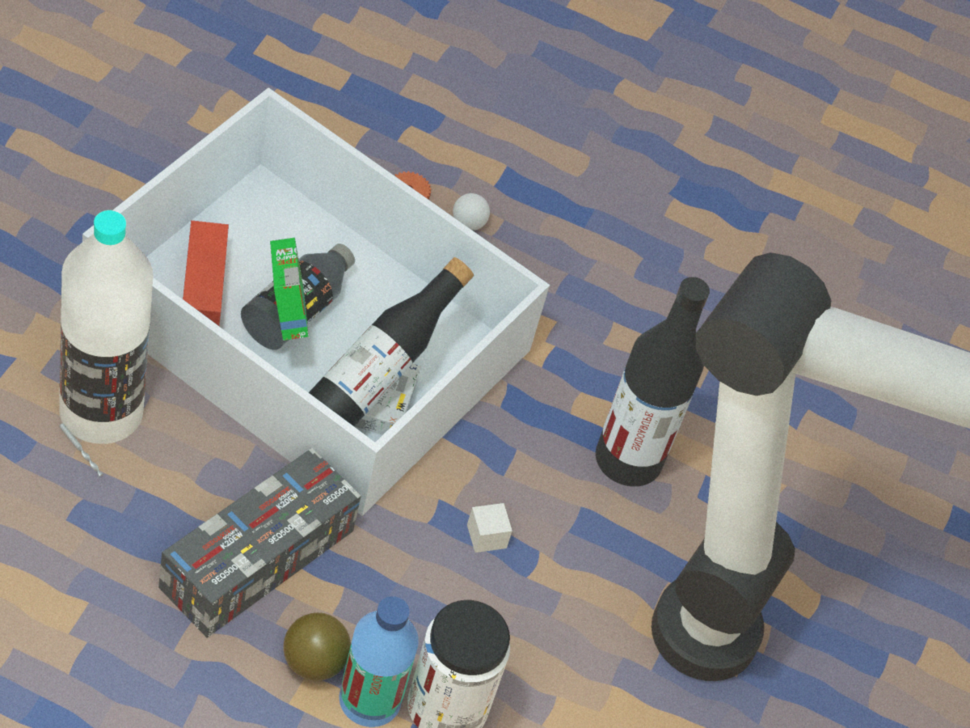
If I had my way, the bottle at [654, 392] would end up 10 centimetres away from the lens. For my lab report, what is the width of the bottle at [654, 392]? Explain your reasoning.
Distance ~ 228.4 cm
Endpoints: (625, 367), (693, 394)
Size in pixels = sqrt((693 - 625)**2 + (394 - 367)**2) = 73 px
Focal length ~ 2220 px
Real size = distance * size in pixels / focal length = 228.4 * 73 / 2220 = 7.5 cm
